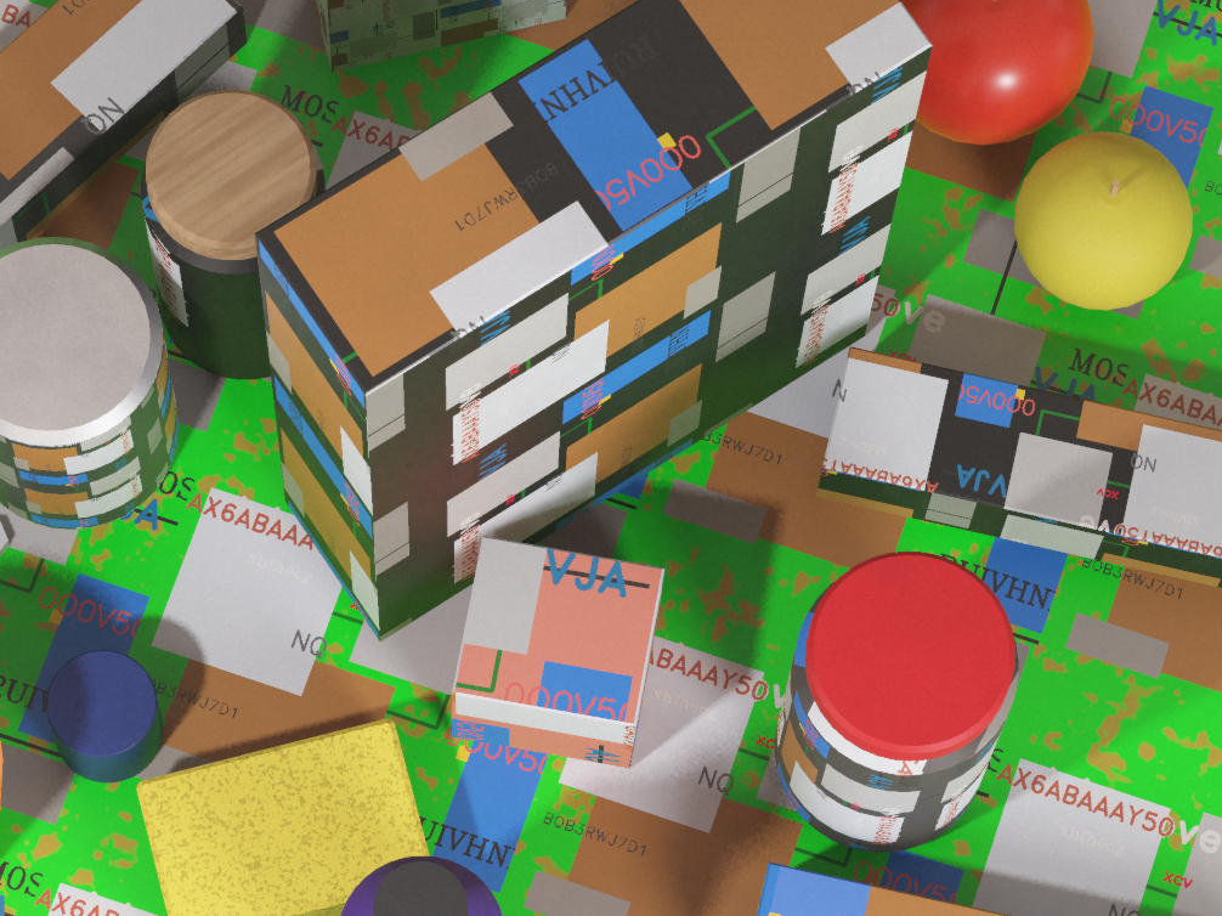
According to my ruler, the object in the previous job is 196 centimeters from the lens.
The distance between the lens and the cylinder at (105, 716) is 182 centimeters.
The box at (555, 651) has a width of 6 centimeters.
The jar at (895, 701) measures 7 centimeters across.
